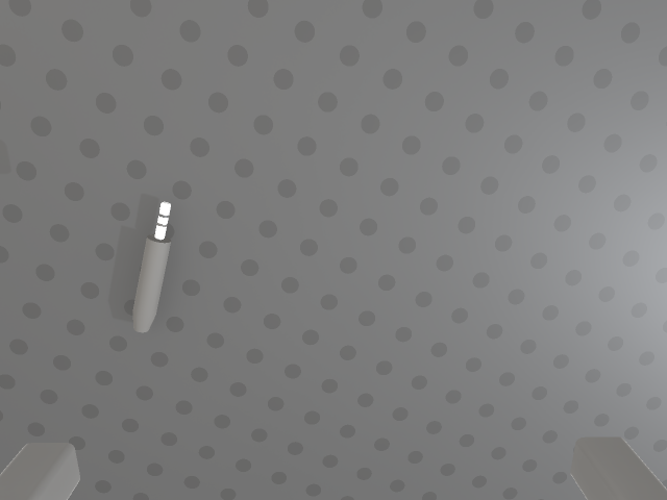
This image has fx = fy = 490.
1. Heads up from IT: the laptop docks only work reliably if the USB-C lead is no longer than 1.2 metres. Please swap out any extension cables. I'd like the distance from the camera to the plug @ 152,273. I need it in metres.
0.182
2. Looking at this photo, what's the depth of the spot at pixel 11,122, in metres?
0.172
